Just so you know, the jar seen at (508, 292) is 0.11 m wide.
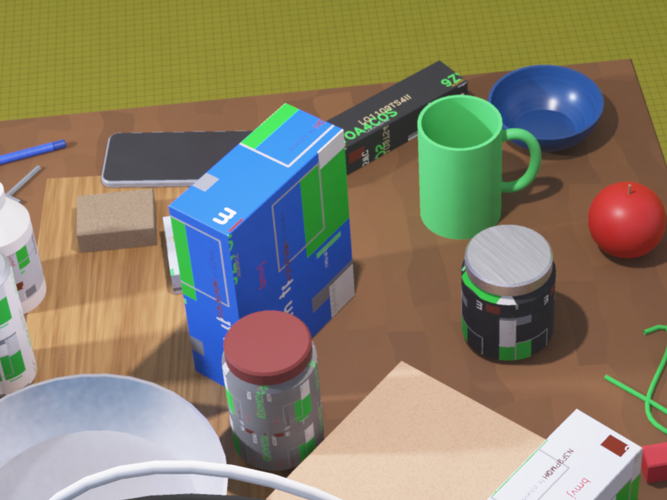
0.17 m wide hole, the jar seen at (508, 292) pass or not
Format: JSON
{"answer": true}
